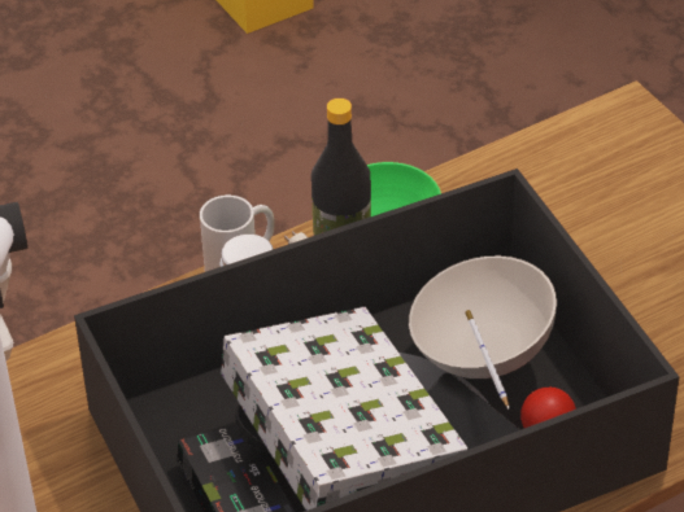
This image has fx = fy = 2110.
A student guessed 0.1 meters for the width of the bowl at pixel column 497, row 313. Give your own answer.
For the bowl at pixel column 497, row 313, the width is 0.18 meters.
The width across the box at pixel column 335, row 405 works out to 0.2 meters.
